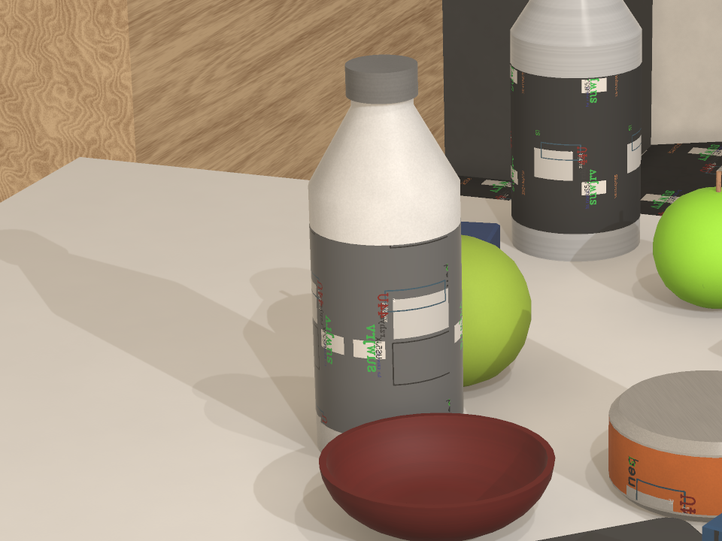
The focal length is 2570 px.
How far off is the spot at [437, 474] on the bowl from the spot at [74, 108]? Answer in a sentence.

In the real scene, the spot at [437, 474] on the bowl and the spot at [74, 108] are separated by 49.5 inches, point to point.

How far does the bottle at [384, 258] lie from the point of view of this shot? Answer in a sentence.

In camera coordinates, the bottle at [384, 258] has a depth of 41.4 inches.

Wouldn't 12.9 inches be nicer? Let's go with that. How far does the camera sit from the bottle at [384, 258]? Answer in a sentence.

The bottle at [384, 258] has a depth from the camera of 41.4 inches.

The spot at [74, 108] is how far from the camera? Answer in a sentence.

The spot at [74, 108] has a depth from the camera of 89.3 inches.

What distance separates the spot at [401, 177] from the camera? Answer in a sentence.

The z-distance from the camera to the spot at [401, 177] is 41.3 inches.

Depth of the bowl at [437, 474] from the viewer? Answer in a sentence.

The bowl at [437, 474] has a depth from the camera of 41.9 inches.

